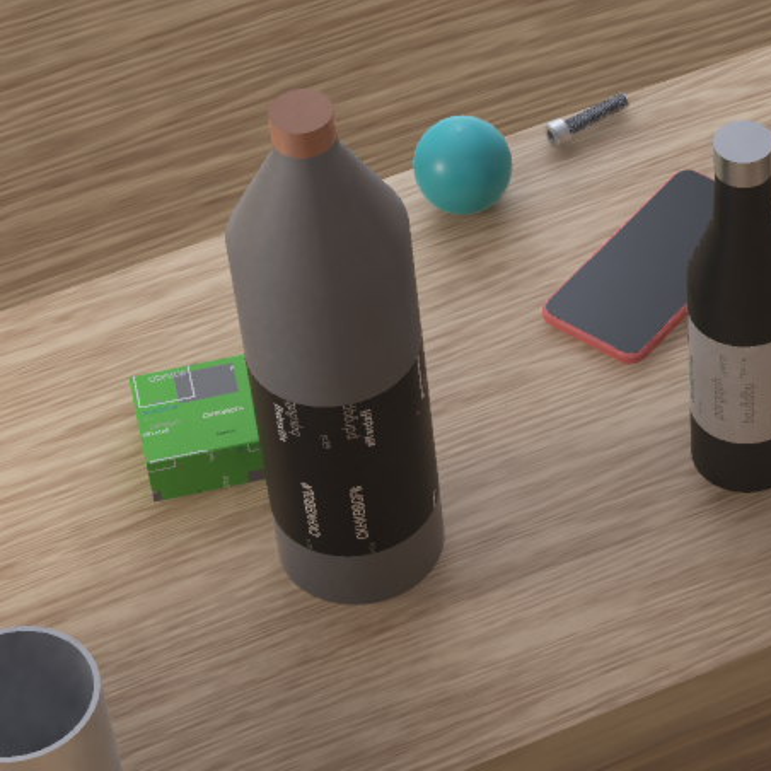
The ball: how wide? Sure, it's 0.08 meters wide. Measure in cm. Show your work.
True size = 8.0 cm (your figure)
So the width is 8.0 cm.
